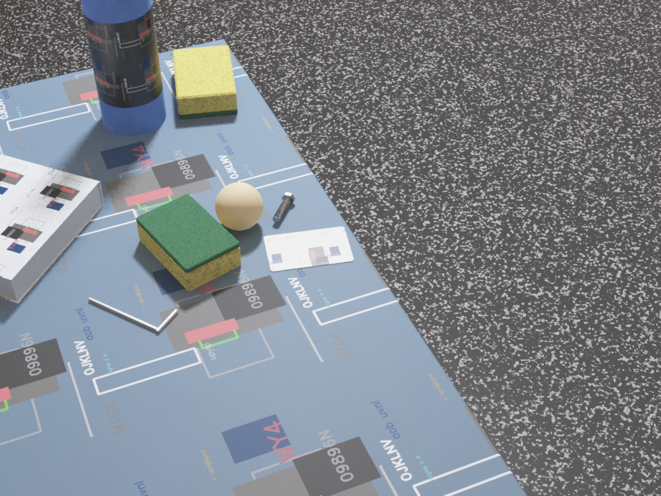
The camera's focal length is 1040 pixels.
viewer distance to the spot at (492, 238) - 2.035 metres
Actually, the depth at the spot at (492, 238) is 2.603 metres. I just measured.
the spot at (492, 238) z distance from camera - 2.603 metres
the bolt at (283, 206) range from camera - 1.414 metres
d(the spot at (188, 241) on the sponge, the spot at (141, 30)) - 0.335 metres
